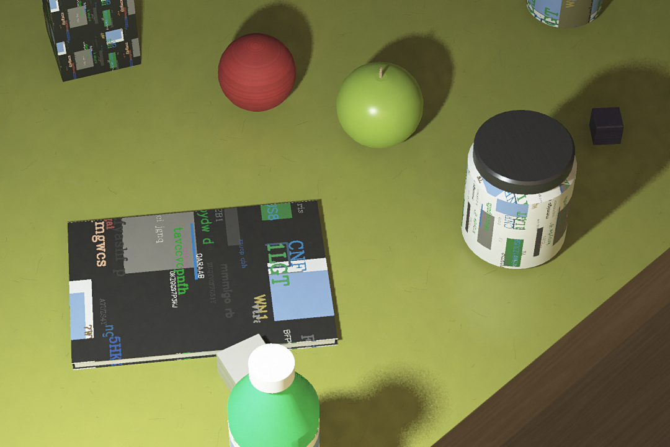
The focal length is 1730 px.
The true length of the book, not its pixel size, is 0.2 meters.
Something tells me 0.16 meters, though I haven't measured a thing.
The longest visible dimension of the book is 0.2 meters.
